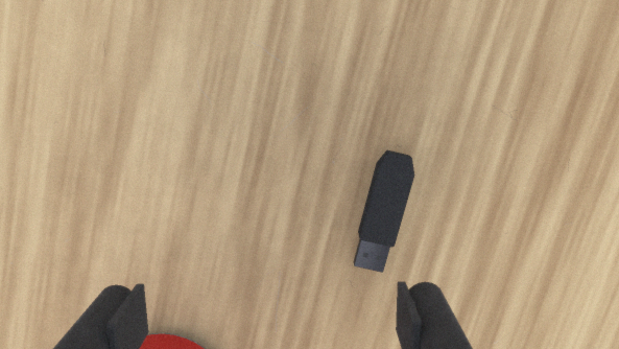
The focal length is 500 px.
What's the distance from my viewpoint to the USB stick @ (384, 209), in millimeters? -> 192 millimeters from the camera.
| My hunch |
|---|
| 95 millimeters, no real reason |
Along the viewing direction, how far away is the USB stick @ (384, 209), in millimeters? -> It's 192 millimeters away.
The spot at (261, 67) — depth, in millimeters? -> It's roughly 190 millimeters from the lens.
